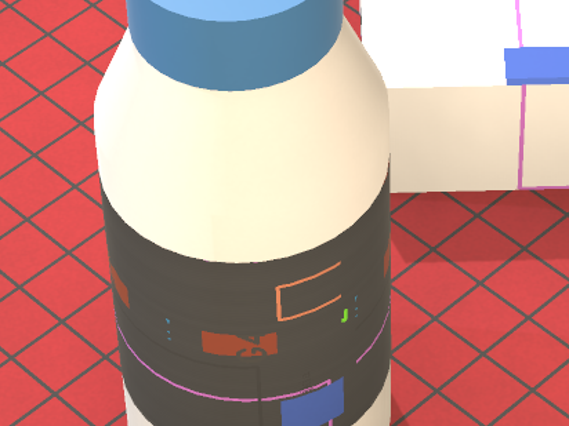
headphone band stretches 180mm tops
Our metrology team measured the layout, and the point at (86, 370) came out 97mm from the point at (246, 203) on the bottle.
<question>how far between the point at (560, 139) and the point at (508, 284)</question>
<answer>approx. 31mm</answer>
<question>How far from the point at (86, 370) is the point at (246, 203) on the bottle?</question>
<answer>97mm</answer>
